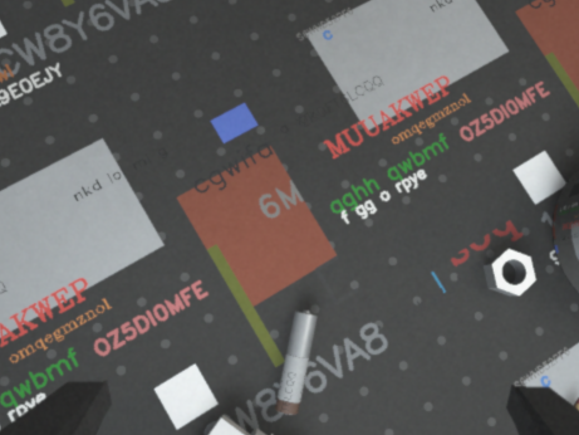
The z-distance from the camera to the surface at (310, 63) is 23.6 cm.
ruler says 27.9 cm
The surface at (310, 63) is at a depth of 27.9 cm.
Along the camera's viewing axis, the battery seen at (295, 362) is 23.5 cm out.
